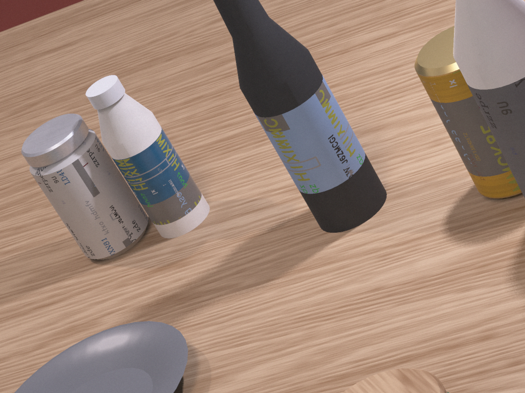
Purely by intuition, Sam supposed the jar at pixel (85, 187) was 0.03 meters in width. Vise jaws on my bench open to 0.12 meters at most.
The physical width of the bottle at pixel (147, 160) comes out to 0.05 meters.
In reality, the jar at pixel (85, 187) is 0.06 meters wide.
